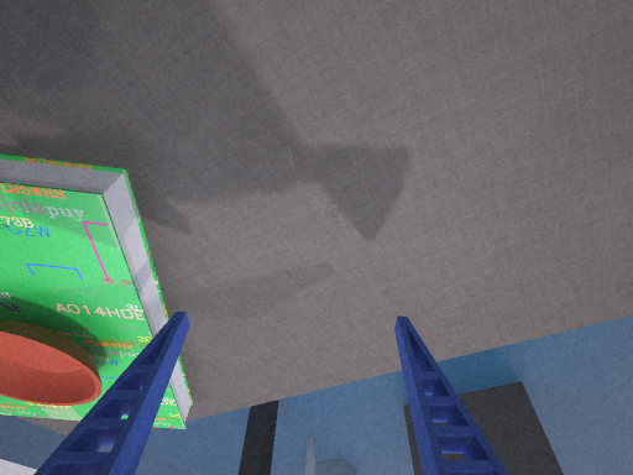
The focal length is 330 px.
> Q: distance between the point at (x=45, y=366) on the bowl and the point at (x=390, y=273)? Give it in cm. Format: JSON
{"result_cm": 20.4}
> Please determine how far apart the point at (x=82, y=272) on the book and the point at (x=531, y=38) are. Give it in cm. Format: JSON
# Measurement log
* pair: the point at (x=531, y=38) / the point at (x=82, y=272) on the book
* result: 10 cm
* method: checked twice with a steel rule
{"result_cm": 10}
